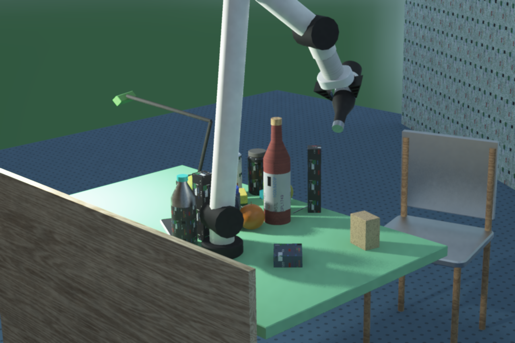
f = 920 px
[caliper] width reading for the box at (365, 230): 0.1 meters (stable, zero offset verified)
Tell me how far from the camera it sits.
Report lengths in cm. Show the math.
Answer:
Physical span = 10.0 cm, as given
Edges: (350, 230), (379, 230)
Span in pixels = 379 - 350 = 29 px
Distance from the camera = focal length * physical span / span in pixels = 920 * 10.0 / 29 = 317.2 cm
